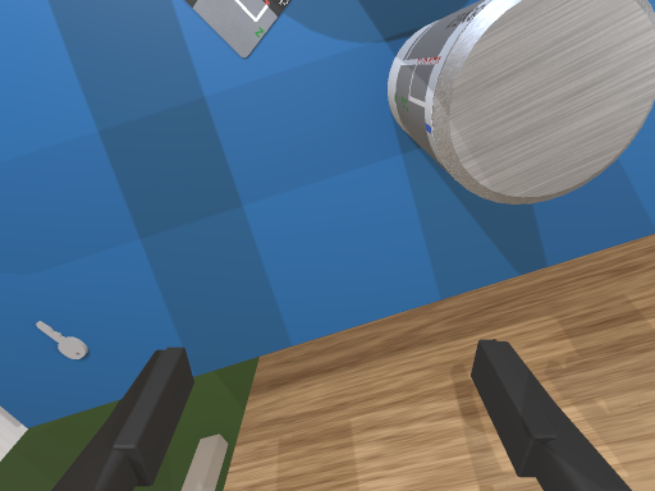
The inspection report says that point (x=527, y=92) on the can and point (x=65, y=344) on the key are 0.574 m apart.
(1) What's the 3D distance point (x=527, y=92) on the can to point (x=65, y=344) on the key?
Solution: 0.574 m
